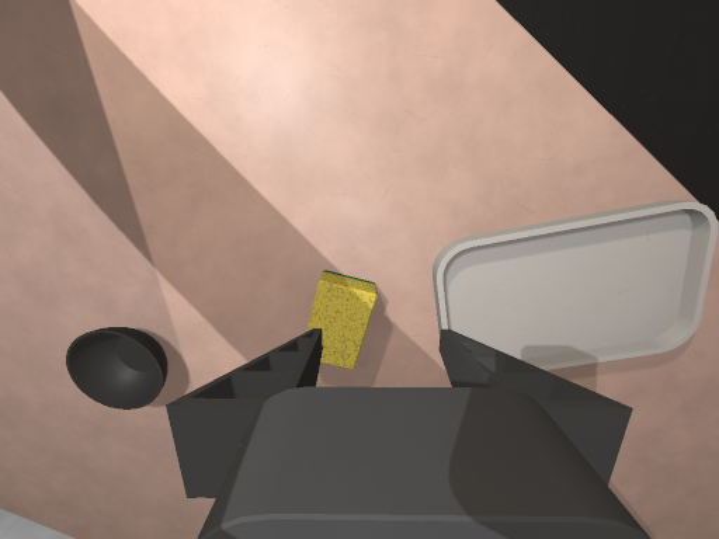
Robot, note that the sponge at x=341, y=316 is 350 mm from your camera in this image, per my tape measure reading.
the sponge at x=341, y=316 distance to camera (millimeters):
350
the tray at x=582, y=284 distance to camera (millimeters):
377
